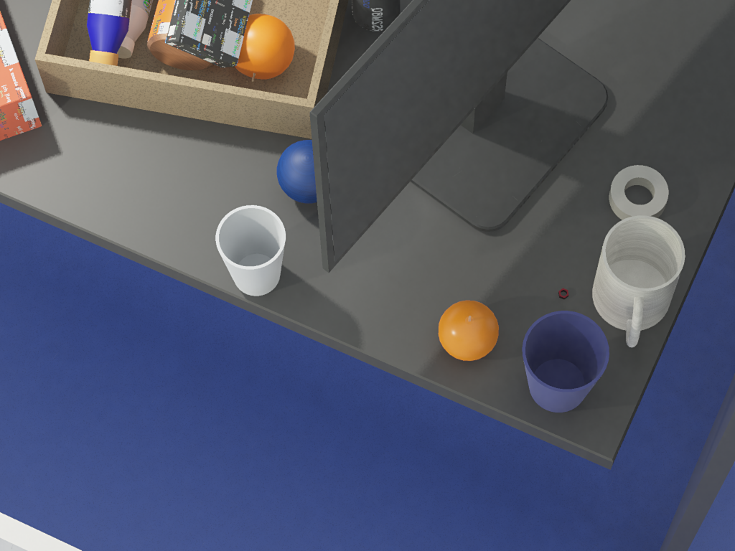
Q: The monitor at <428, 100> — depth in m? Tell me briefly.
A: That's 1.92 metres.
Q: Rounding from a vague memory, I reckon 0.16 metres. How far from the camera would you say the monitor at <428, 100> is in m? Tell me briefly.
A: About 1.92 metres.
